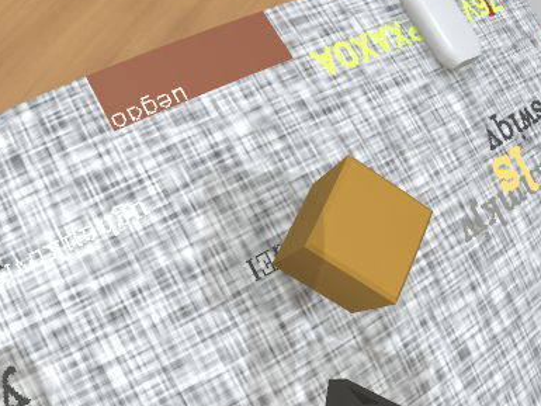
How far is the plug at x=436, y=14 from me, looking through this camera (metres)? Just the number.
0.22
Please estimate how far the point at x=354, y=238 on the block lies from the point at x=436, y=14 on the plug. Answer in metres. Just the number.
0.116
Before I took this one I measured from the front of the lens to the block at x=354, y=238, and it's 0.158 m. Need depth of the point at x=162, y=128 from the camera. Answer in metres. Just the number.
0.184
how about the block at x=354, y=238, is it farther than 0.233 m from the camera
nope
